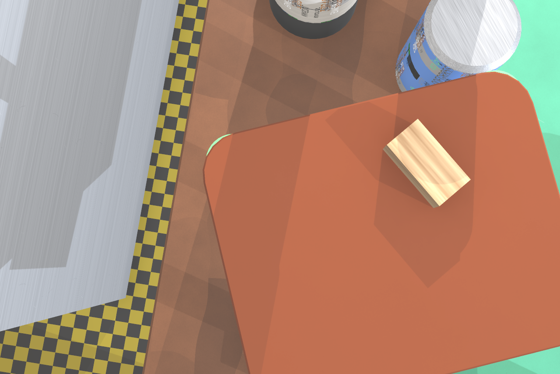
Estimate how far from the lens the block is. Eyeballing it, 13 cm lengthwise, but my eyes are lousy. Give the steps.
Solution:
Physical span ≈ 4.1 cm
Edge pixels: (400, 133), (452, 194)
Span in the image = √((452 - 400)² + (194 - 133)²) = 80 px
Focal length ≈ 680 px
Depth = focal length · physical span / span in the image = 680 · 4.1 / 80 = 34.8 cm
